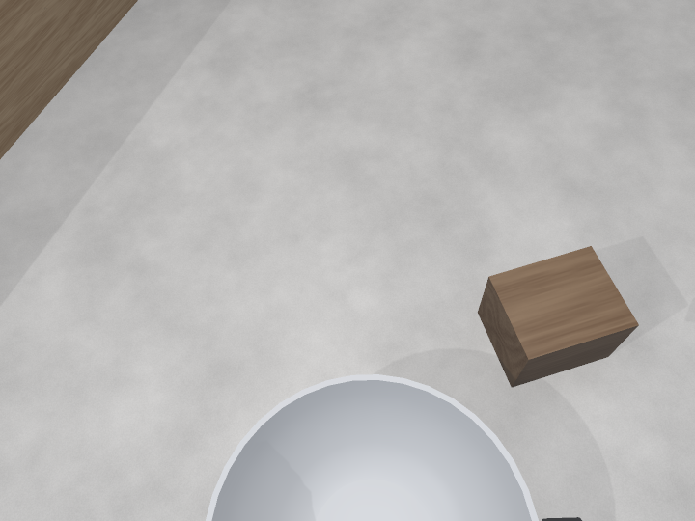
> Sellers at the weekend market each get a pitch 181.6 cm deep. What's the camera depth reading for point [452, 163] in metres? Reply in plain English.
0.418 meters from the camera.
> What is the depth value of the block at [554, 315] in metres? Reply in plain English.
Approximately 0.303 meters.
